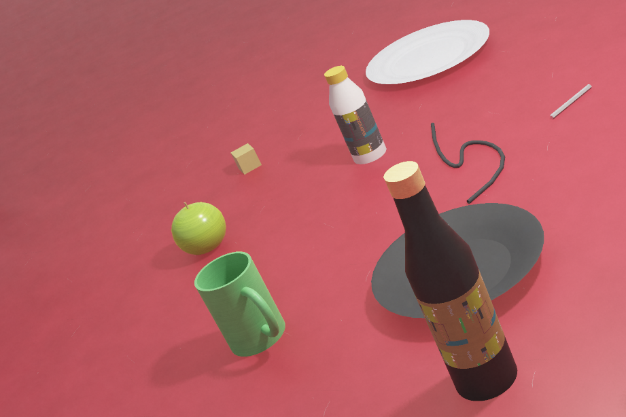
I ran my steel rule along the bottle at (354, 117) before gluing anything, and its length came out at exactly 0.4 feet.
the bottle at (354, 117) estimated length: 0.4 feet
